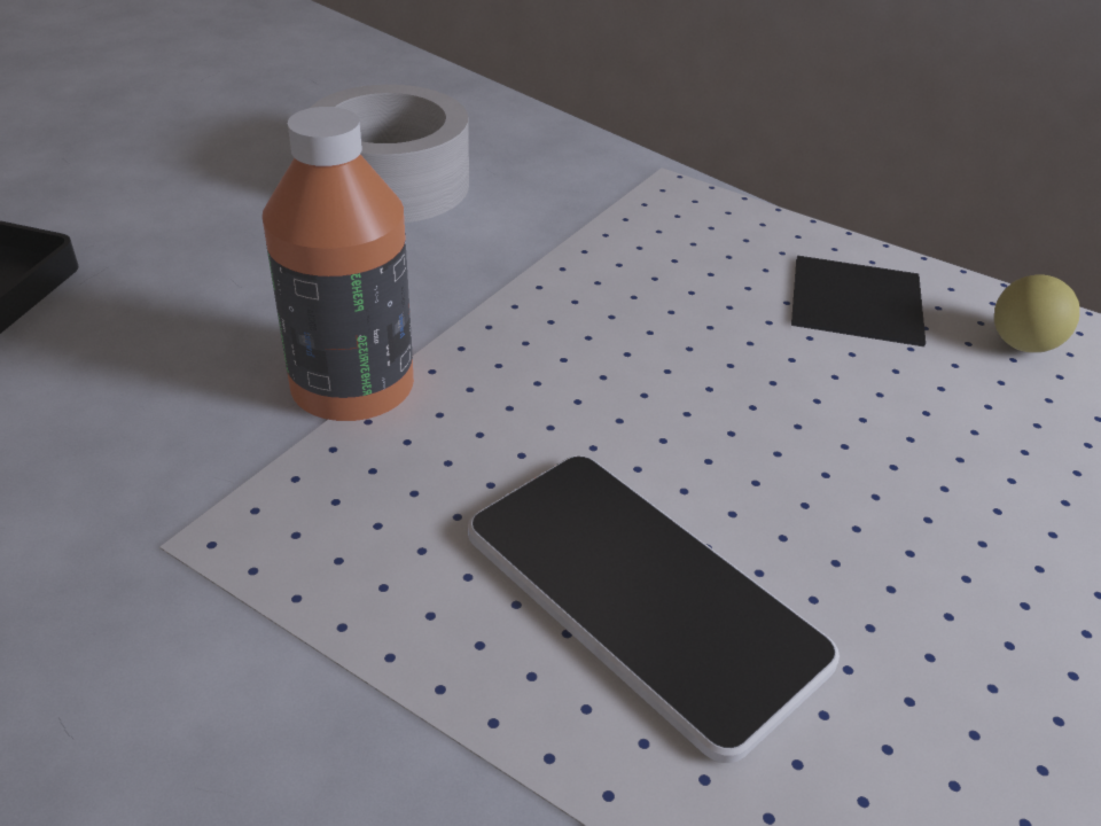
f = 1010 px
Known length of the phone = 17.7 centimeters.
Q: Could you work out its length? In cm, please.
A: 17.7 centimeters.
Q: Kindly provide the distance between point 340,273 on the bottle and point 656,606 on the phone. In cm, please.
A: 22.9 centimeters.
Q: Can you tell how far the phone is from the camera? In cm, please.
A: 47.6 centimeters.
